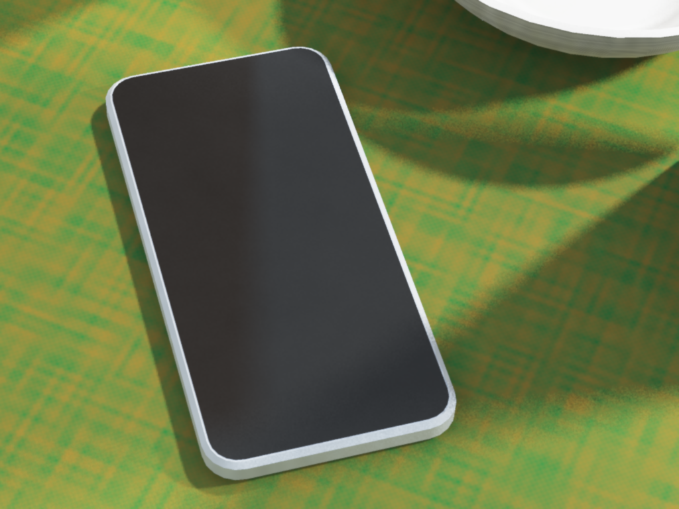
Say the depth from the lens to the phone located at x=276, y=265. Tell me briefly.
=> Estimated at 56.2cm.
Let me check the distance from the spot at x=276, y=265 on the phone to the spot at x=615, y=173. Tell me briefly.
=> Straight line: 11cm.
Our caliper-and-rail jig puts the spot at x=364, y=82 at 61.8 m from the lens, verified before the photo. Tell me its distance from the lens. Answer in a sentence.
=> Roughly 61.8cm. The 61.8 m figure must have the wrong number or unit.
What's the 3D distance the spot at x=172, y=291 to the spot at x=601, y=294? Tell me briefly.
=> Roughly 12.2cm.
